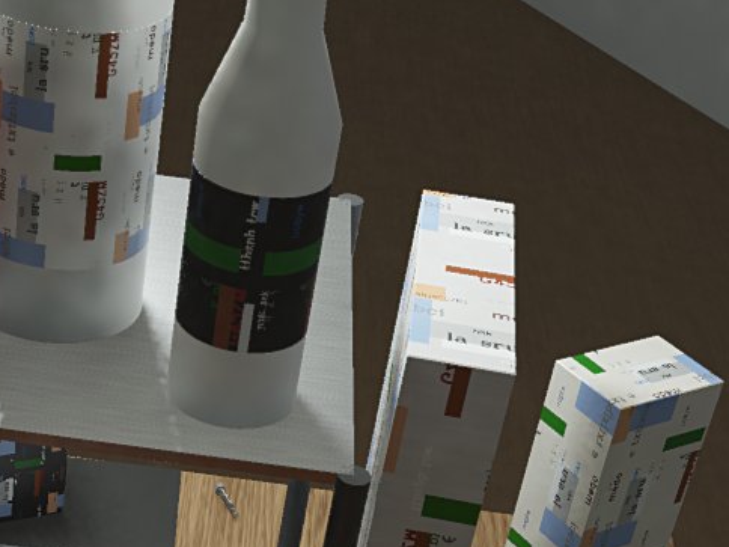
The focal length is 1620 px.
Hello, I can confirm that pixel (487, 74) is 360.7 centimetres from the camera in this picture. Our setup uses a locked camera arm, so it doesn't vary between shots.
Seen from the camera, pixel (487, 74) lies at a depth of 360.7 centimetres.
